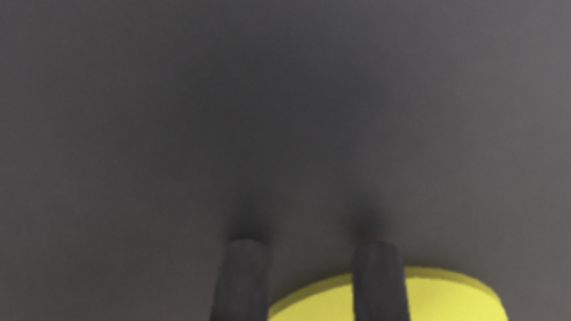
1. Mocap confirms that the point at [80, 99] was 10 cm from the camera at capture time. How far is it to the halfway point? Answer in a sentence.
That comes to 5 cm.
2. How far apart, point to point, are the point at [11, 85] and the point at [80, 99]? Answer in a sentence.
The segment joining the point at [11, 85] and the point at [80, 99] has a length of 1.2 cm.
